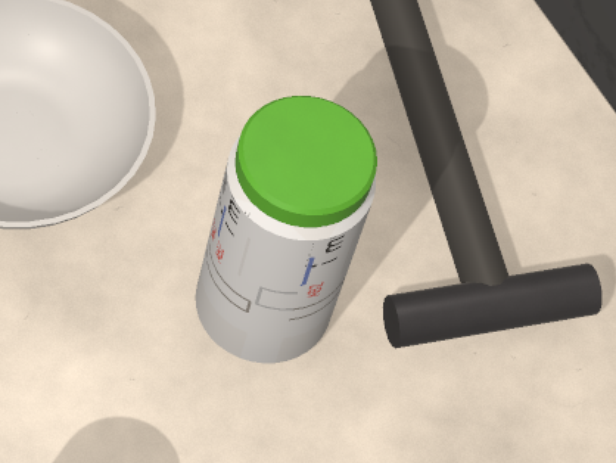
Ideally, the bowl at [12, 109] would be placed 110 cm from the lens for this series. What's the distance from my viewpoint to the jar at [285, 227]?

~101.2 cm

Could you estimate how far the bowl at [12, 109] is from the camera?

~117.1 cm

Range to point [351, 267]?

~116.1 cm

